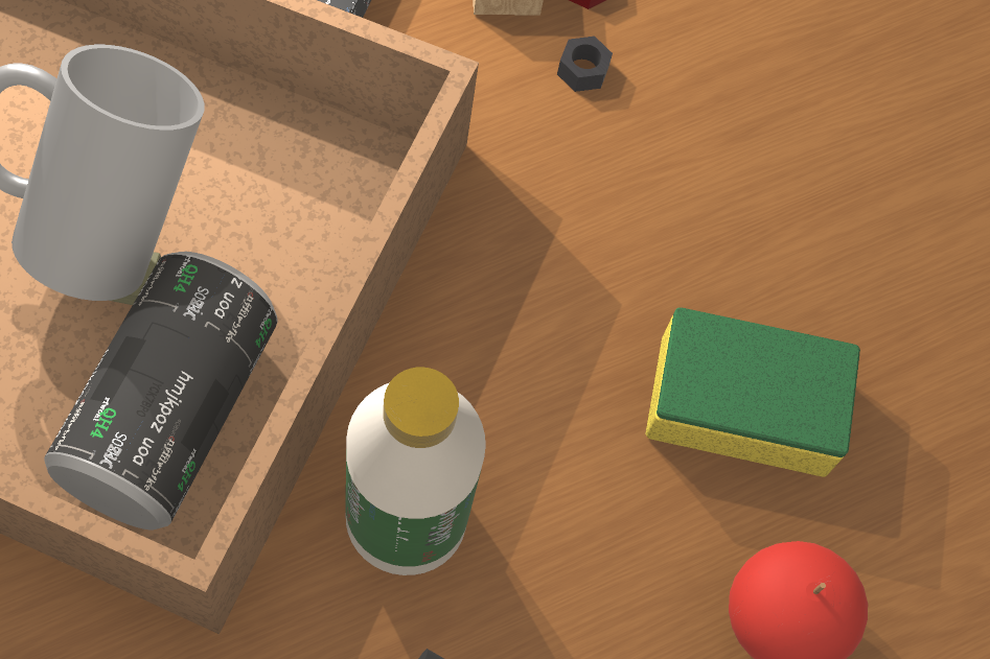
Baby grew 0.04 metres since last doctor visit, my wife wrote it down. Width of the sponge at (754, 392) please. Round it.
0.07 metres, roughly.

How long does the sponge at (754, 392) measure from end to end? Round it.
Around 0.09 metres, longest side.

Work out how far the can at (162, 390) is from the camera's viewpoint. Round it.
It's roughly 0.67 metres from the lens.

